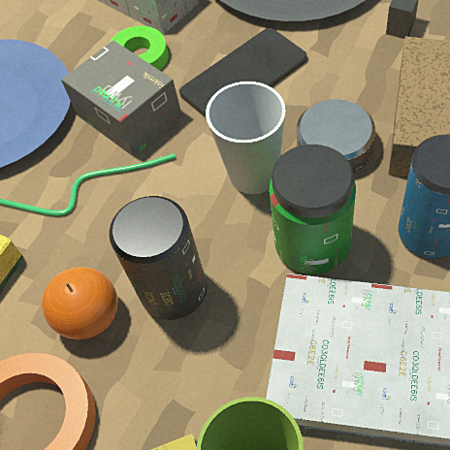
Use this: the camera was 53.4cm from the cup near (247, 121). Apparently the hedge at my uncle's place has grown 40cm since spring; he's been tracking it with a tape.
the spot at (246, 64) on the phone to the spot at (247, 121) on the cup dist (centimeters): 10
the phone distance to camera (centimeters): 61.1
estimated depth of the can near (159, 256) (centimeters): 41.5
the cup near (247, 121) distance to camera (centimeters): 53.4
